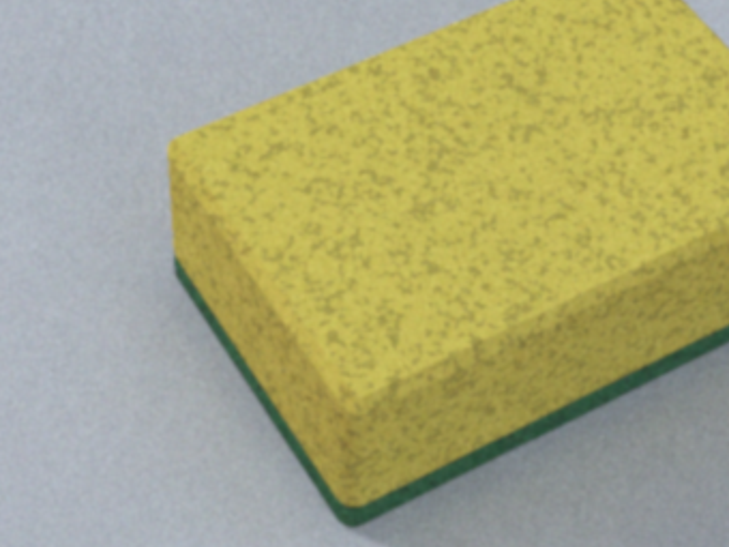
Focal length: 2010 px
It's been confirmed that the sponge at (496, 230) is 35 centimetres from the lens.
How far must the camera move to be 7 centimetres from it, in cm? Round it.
28

